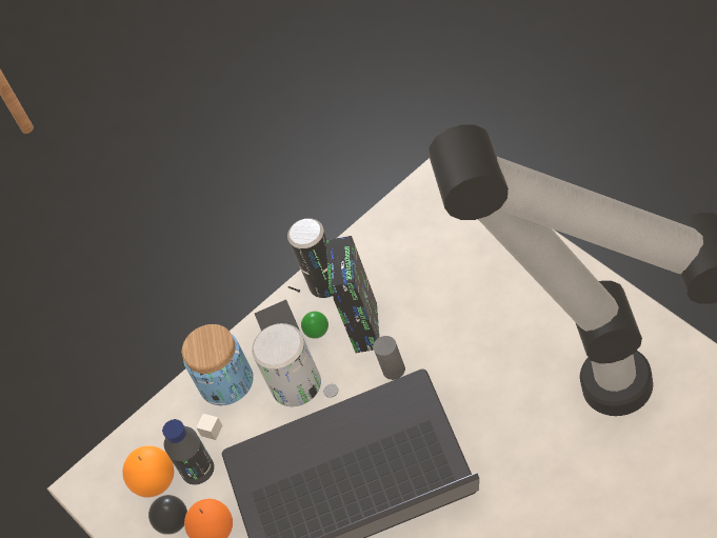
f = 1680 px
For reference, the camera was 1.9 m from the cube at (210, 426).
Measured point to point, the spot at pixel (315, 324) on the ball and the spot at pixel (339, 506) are 0.2 m apart.
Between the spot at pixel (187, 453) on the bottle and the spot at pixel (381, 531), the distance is 0.2 m.
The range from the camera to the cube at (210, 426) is 1.9 m.
